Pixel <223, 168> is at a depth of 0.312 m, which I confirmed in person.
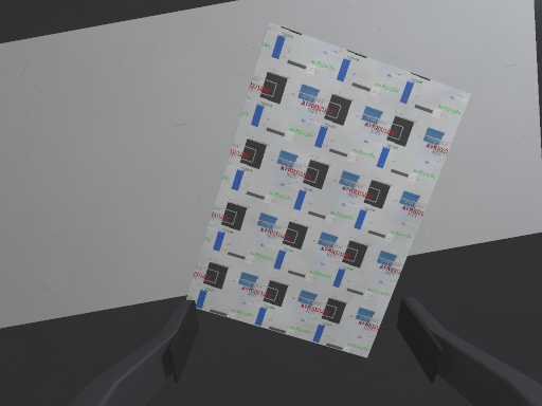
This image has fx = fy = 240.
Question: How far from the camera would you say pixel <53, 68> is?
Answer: Approx. 0.295 m

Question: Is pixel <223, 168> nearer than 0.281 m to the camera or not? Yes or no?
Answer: No

